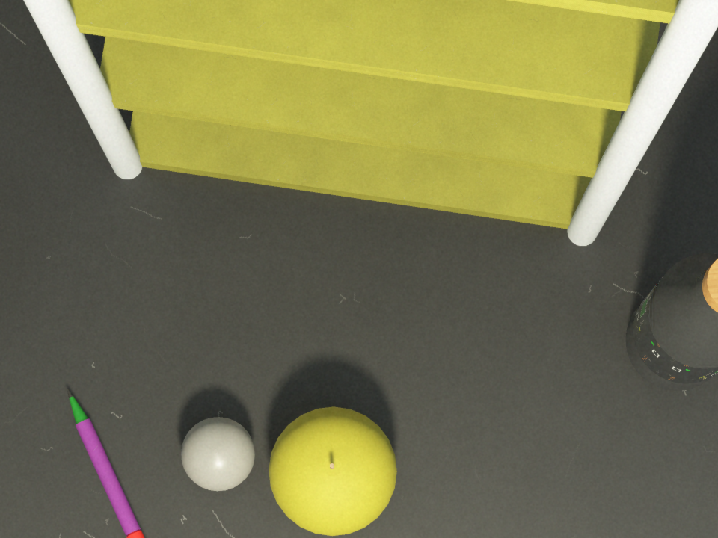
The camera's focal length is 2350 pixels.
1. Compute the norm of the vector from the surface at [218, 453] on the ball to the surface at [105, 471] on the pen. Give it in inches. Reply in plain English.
That's roughly 3 in.
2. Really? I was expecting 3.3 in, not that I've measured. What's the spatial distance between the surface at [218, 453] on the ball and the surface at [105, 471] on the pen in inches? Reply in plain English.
Just about 3 in.
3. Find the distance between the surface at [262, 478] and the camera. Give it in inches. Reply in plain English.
Estimated at 54.5 in.
